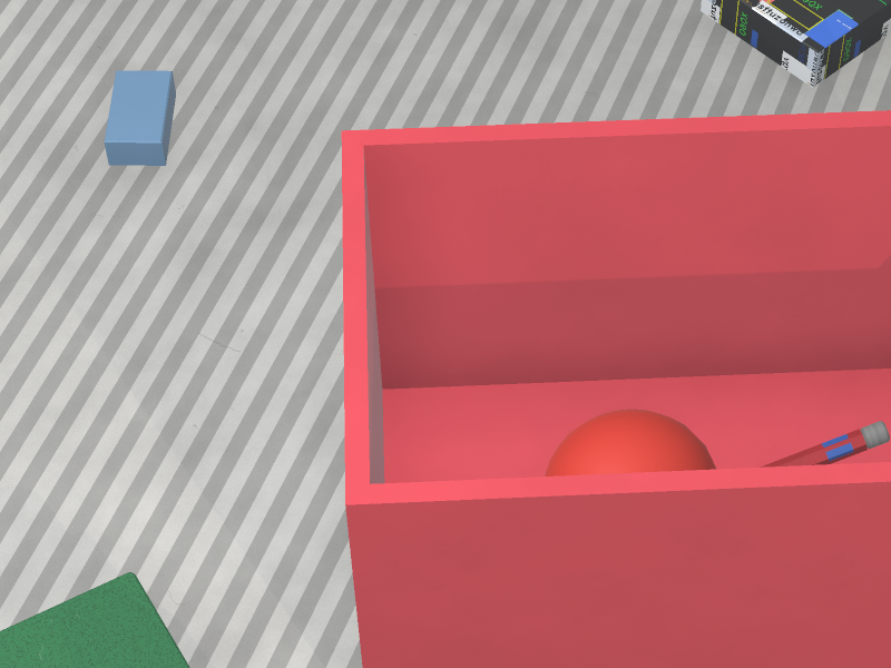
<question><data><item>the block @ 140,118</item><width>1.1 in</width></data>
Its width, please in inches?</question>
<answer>1.1 in</answer>
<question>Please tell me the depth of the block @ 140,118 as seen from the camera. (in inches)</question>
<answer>Roughly 37.8 in</answer>
